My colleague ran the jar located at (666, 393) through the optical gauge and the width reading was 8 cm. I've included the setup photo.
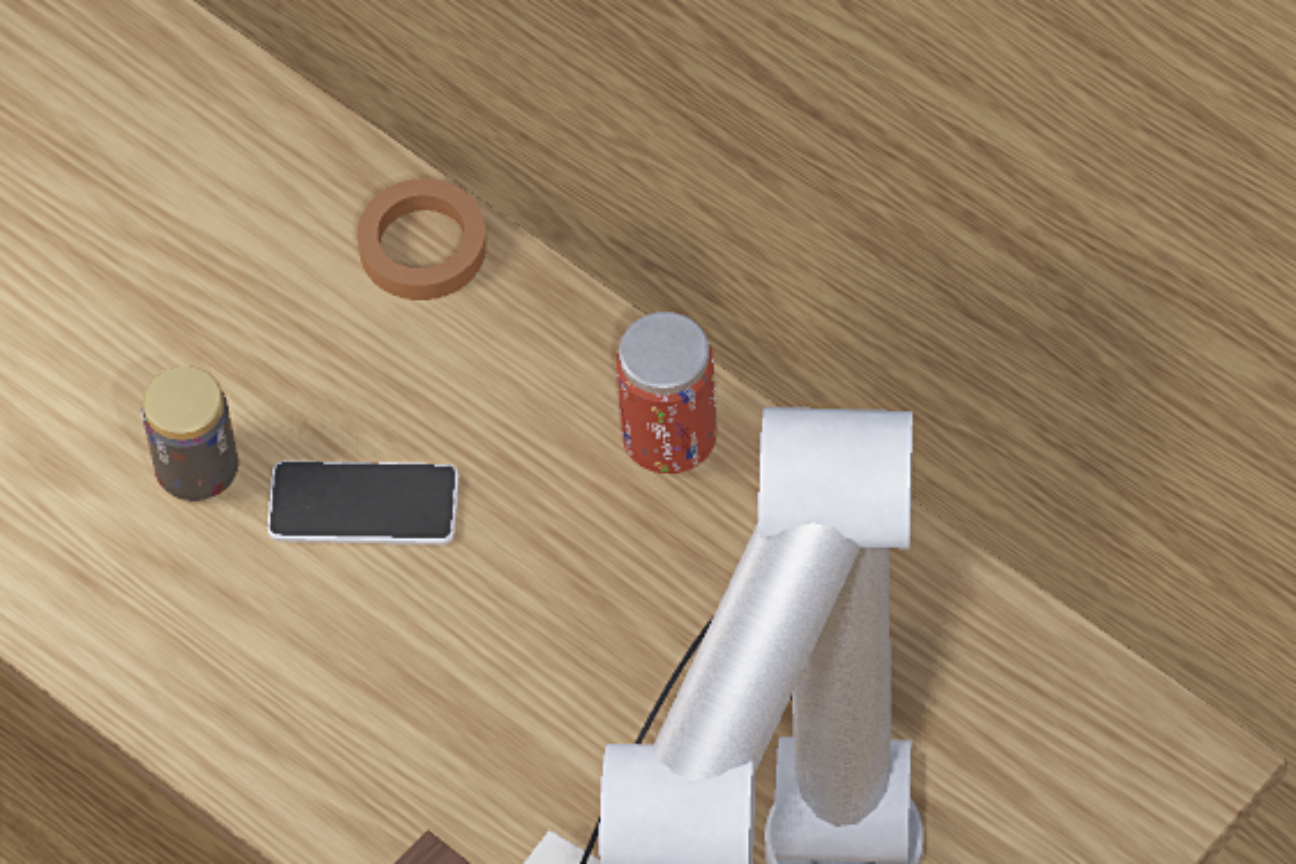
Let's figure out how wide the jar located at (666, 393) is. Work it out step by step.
True size ≈ 8.0 cm (as stated)
So the width is 8.0 cm.
